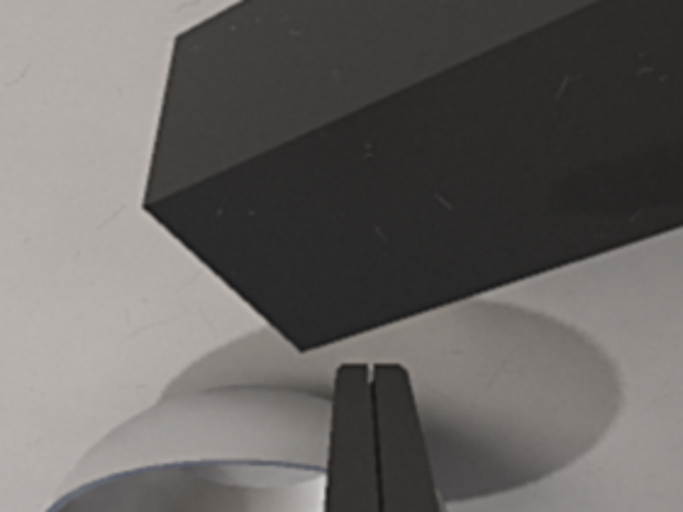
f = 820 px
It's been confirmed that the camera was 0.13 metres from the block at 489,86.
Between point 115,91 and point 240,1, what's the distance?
Straight line: 0.041 metres.

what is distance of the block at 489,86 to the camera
That's 0.13 metres.

